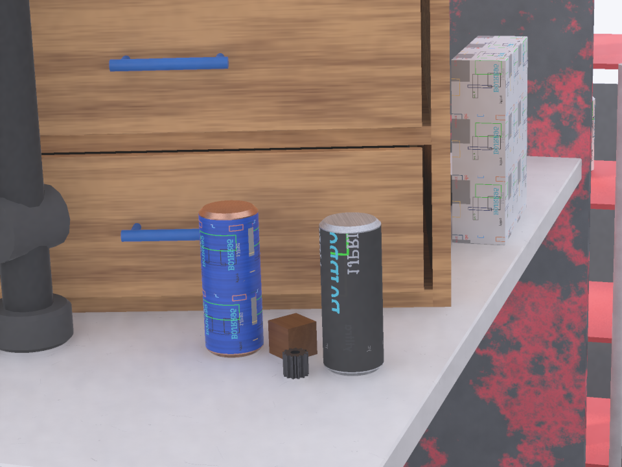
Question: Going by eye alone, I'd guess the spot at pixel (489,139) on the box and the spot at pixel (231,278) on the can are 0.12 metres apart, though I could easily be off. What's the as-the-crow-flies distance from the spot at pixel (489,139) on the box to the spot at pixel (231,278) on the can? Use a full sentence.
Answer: The vector from the spot at pixel (489,139) on the box to the spot at pixel (231,278) on the can has a length of 0.42 metres.

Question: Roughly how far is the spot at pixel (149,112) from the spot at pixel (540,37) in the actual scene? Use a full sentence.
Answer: The segment joining the spot at pixel (149,112) and the spot at pixel (540,37) has a length of 0.76 metres.

